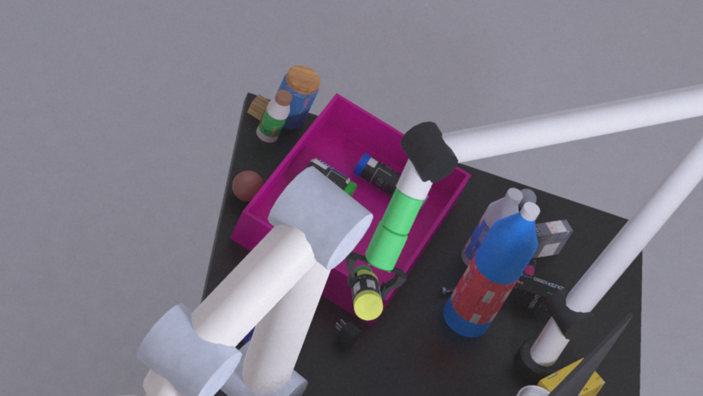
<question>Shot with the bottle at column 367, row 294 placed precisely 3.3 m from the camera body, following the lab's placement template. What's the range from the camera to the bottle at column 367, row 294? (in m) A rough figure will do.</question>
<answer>It's 3.3 m away.</answer>
